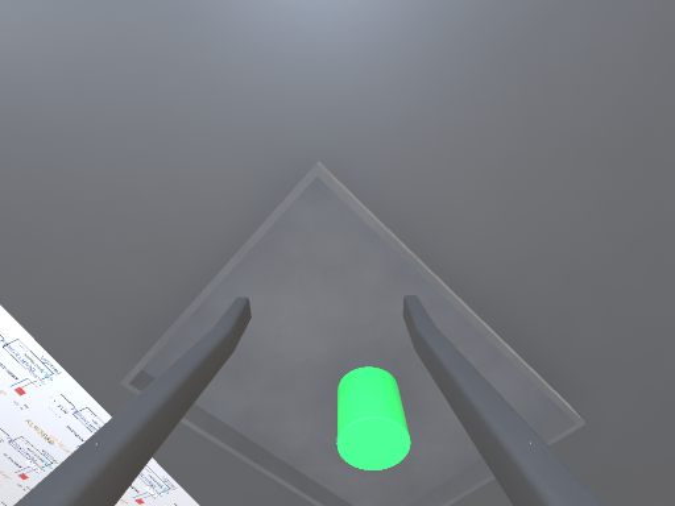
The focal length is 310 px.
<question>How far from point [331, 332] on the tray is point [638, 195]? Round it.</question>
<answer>About 19 cm, straight-line.</answer>
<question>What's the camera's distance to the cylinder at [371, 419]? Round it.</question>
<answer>About 17 cm from the camera.</answer>
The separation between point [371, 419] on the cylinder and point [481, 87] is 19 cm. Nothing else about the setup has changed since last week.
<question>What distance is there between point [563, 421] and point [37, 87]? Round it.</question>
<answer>Straight line: 39 cm.</answer>
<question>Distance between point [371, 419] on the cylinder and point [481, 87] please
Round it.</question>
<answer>I get 19 cm.</answer>
